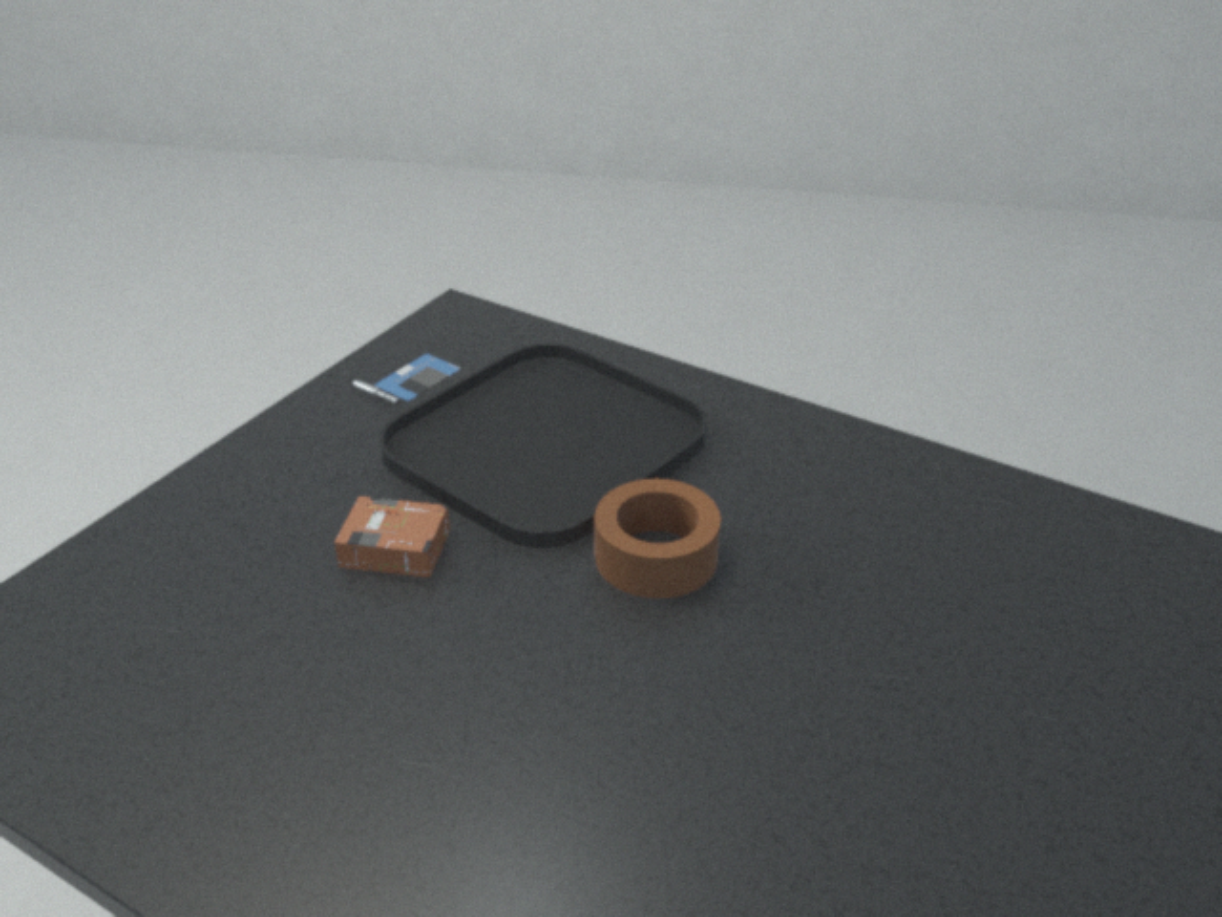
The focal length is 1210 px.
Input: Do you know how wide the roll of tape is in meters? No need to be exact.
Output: approx. 0.11 metres
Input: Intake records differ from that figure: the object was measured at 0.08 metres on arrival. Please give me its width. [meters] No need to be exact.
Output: 0.08 metres
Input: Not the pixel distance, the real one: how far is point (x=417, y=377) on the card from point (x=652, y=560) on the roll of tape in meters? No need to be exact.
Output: approx. 0.33 metres
